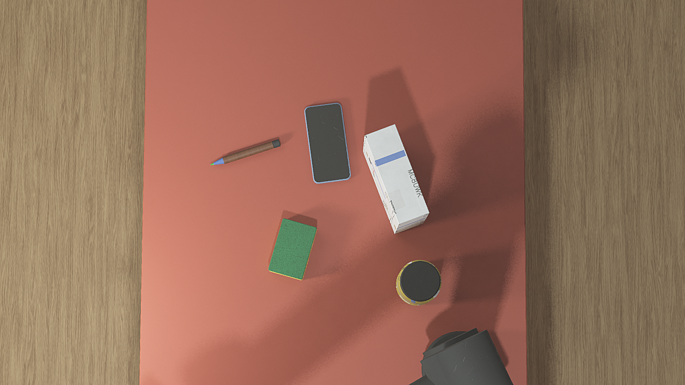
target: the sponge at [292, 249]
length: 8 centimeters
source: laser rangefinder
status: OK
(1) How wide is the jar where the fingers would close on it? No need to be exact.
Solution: 7 centimeters
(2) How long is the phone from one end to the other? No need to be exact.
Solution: 12 centimeters
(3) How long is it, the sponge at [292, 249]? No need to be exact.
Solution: 8 centimeters
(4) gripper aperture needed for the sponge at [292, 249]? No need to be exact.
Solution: 5 centimeters
